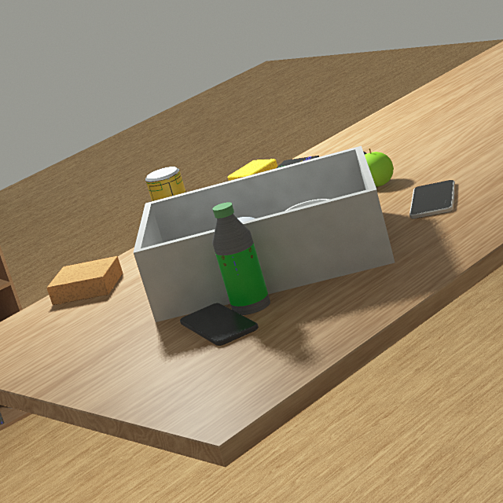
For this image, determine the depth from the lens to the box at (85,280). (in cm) Estimated at 217 cm.
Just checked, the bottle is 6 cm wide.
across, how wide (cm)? I'll go with the given 6 cm.
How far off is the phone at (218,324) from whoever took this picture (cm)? The depth is 196 cm.
